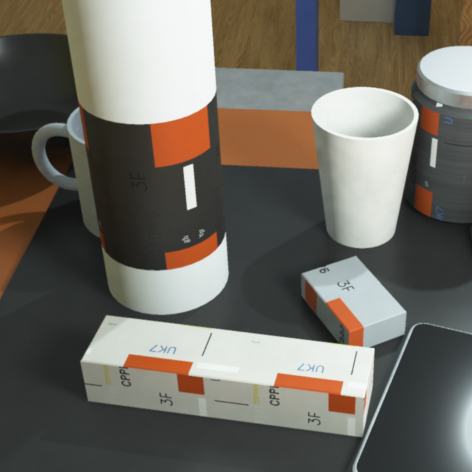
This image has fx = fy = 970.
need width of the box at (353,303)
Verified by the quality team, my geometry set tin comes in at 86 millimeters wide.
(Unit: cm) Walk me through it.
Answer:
Distance ~ 67.8 cm
Endpoints: (325, 325), (380, 282)
Size in pixels = sqrt((380 - 325)**2 + (325 - 282)**2) = 70 px
True size = distance * size in pixels / focal length = 67.8 * 70 / 970 = 4.9 cm
